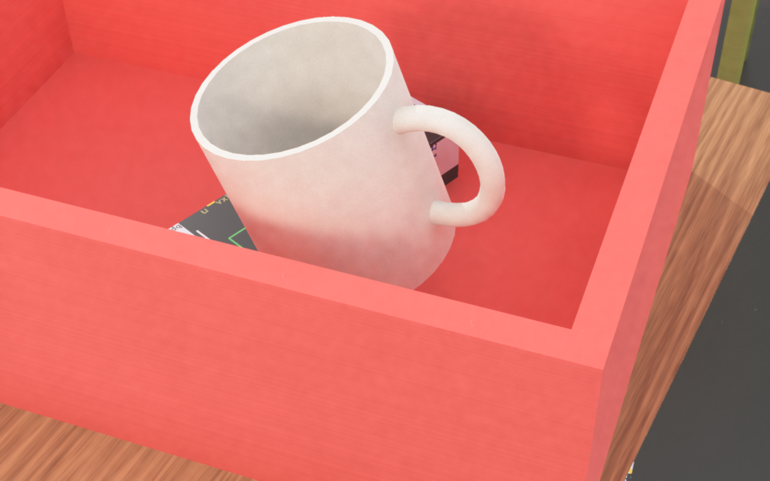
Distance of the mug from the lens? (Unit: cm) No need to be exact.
48
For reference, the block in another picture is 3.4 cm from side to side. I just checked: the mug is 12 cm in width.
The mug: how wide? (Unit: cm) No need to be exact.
12
